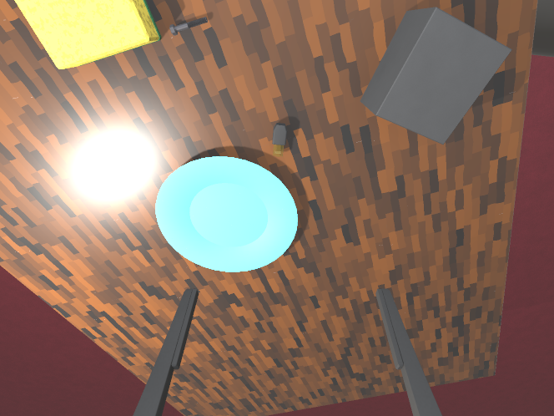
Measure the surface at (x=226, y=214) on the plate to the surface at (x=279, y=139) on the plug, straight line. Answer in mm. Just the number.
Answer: 131
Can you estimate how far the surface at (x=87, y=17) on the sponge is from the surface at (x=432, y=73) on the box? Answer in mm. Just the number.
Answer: 297
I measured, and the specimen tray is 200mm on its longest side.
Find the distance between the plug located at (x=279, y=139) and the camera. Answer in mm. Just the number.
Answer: 314
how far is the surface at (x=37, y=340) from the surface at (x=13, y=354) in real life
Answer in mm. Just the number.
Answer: 287
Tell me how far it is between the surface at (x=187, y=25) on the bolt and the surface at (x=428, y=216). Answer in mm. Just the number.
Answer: 371
